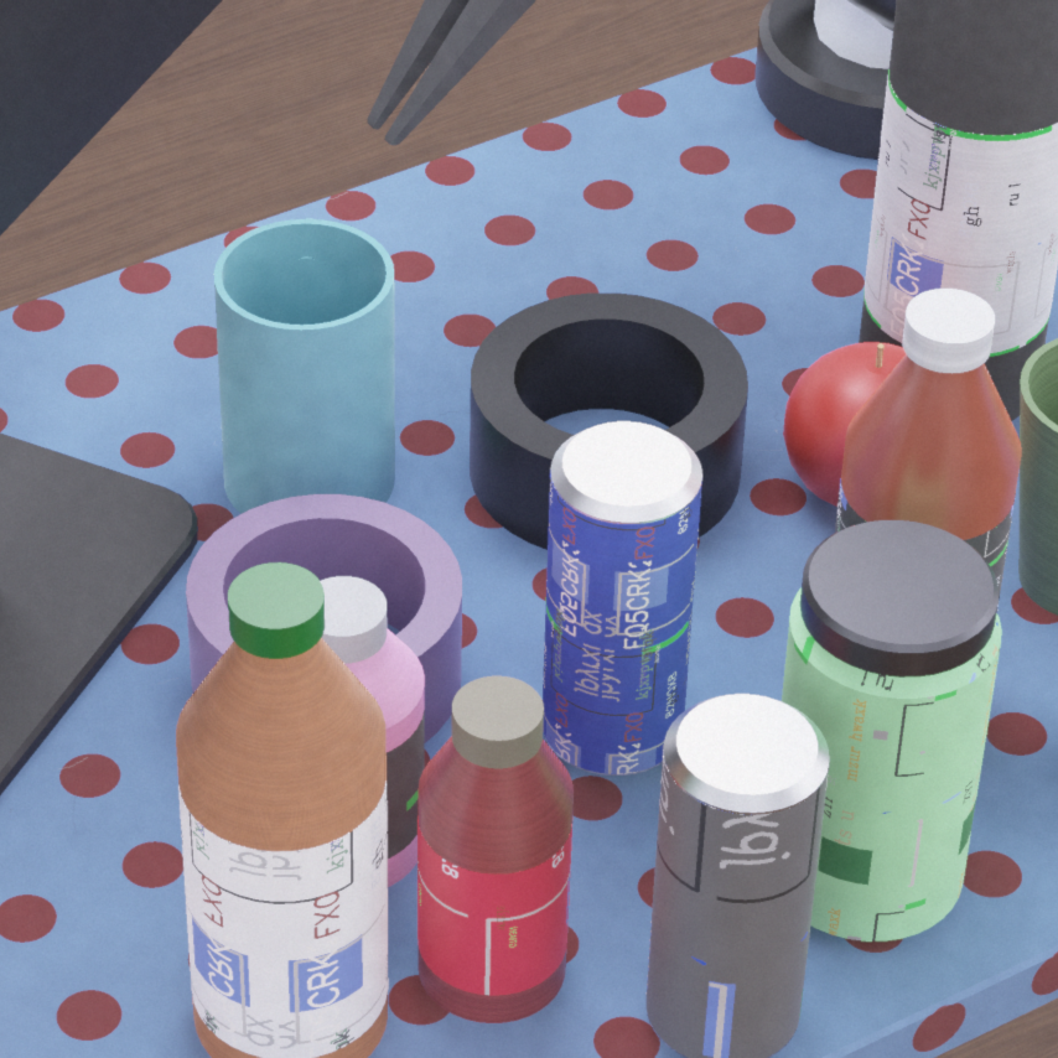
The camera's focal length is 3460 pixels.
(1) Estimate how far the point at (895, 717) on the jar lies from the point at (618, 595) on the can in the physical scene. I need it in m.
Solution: Roughly 0.121m.
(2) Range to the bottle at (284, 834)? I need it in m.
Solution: Roughly 1.095m.
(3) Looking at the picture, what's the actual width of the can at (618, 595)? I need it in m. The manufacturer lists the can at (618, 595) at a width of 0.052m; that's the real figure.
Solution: 0.052m.
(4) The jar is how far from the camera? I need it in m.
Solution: Roughly 1.14m.
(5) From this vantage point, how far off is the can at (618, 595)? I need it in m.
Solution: Roughly 1.218m.
